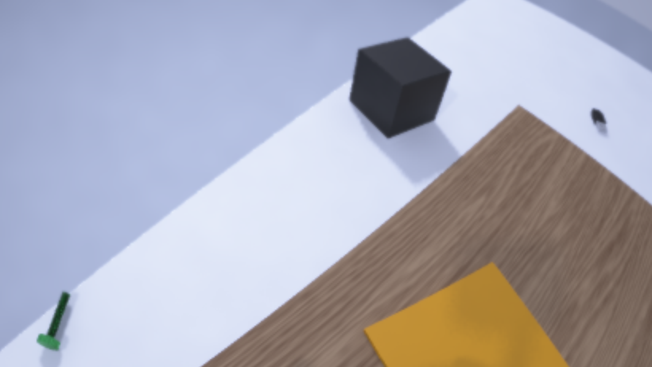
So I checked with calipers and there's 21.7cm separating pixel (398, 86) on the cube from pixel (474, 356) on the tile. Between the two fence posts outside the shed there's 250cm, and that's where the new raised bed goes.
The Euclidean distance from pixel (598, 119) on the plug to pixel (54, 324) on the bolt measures 57cm.
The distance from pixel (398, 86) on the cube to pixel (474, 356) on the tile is 21.7cm.
